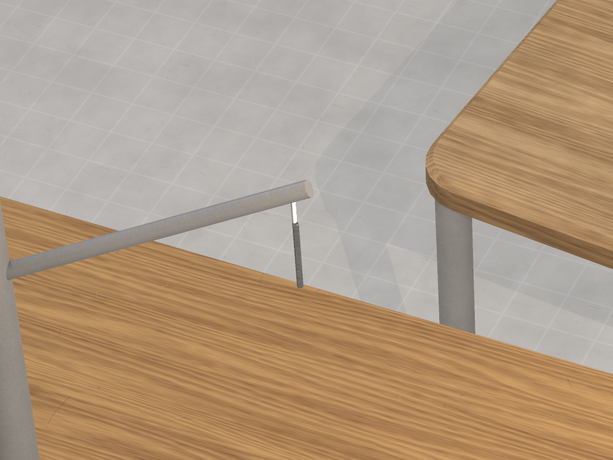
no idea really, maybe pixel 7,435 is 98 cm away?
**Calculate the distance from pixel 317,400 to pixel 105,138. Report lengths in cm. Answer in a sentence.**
Measured point to point, pixel 317,400 and pixel 105,138 are 139 centimeters apart.

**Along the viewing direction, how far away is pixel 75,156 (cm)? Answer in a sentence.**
Pixel 75,156 is at a depth of 332 centimeters.

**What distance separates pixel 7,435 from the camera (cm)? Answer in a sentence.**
Pixel 7,435 sits 170 centimeters from the camera.

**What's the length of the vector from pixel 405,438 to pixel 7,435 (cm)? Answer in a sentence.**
The direct distance between pixel 405,438 and pixel 7,435 works out to 33 centimeters.

